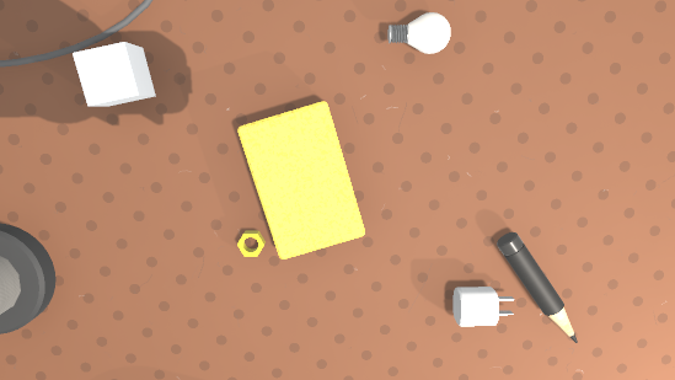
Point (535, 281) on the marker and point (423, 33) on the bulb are 21.8 centimeters apart.
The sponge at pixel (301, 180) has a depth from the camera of 39.8 centimeters.
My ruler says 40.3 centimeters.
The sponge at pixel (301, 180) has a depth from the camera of 40.3 centimeters.
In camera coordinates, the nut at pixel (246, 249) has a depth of 43 centimeters.
